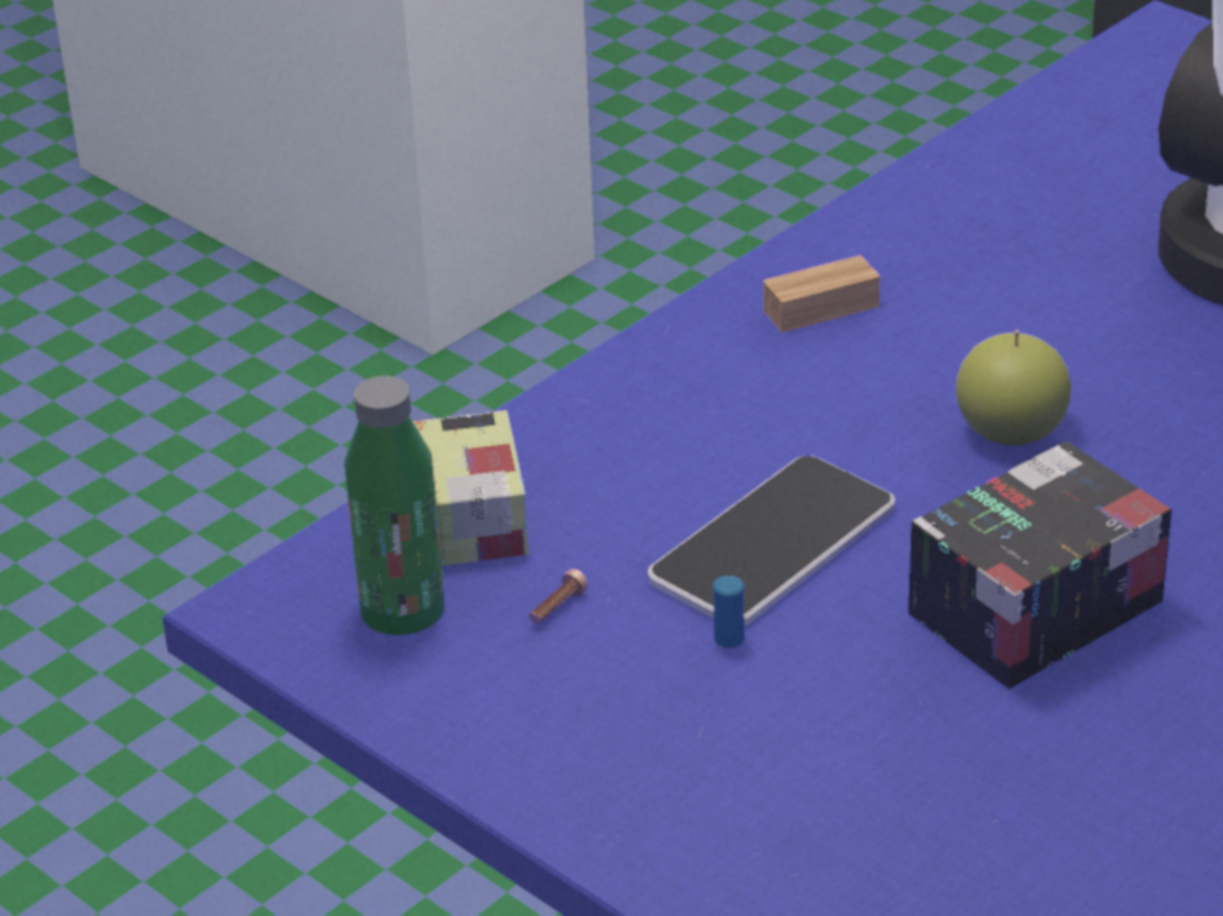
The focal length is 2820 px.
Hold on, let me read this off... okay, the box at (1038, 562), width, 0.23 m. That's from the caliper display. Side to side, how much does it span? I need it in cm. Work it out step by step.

Actual size: about 23.0 cm (as stated)
No estimate is needed, so the answer is 23.0 cm.
